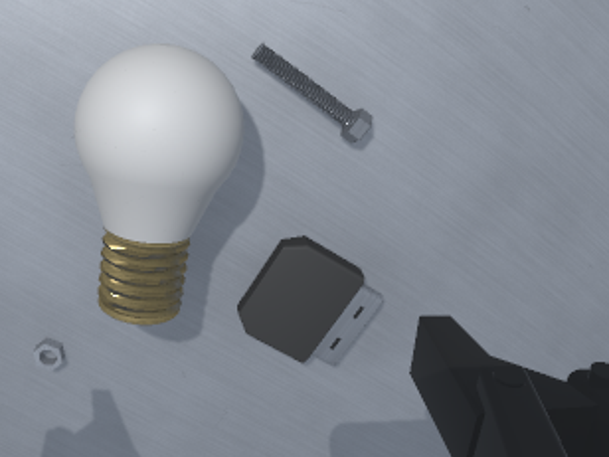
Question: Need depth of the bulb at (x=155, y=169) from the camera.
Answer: That's 0.171 metres.

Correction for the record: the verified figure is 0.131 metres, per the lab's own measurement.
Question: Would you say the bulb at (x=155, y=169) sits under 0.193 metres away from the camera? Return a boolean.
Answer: true

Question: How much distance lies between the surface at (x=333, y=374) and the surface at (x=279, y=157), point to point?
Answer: I get 0.063 metres.

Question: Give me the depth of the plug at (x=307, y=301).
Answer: The depth is 0.175 metres.

